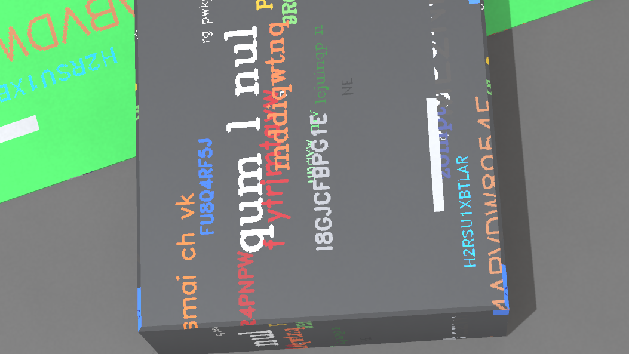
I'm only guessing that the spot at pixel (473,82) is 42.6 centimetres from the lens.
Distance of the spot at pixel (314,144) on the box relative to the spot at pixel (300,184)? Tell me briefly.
Around 0.9 centimetres.
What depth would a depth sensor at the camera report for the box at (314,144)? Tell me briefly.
Roughly 32 centimetres.
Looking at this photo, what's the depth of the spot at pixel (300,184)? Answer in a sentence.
Its depth is about 31.8 centimetres.
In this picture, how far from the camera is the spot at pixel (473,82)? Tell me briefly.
32.1 centimetres.
